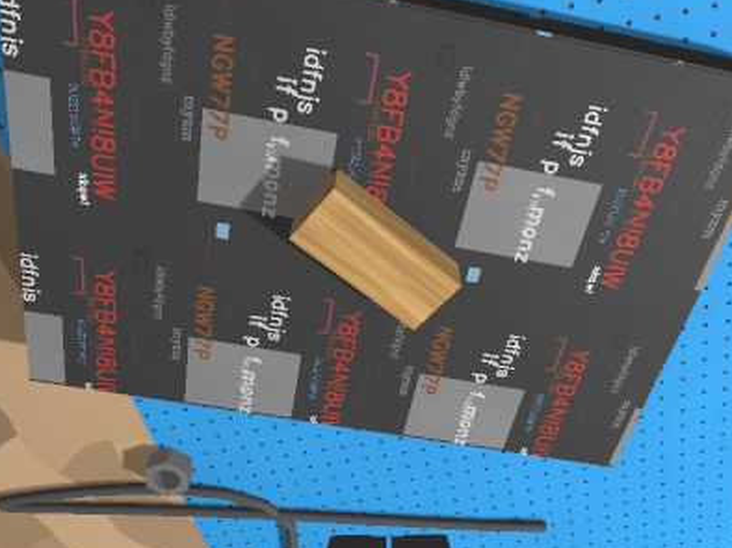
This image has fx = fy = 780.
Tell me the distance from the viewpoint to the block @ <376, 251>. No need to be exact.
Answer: 26 cm
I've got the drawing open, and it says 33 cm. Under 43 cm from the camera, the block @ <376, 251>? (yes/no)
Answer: yes
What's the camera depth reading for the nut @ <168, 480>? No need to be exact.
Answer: 46 cm
